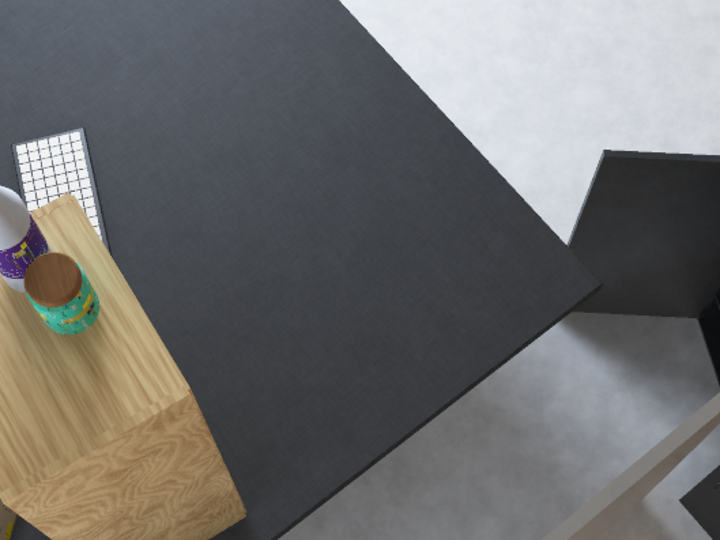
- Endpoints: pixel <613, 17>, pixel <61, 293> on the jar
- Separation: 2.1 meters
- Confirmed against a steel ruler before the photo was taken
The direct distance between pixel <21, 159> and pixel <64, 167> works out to 0.08 meters.
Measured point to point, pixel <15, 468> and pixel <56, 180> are 0.92 meters apart.
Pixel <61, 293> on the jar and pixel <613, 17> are 2.1 meters apart.
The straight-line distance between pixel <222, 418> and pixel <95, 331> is 0.65 meters.
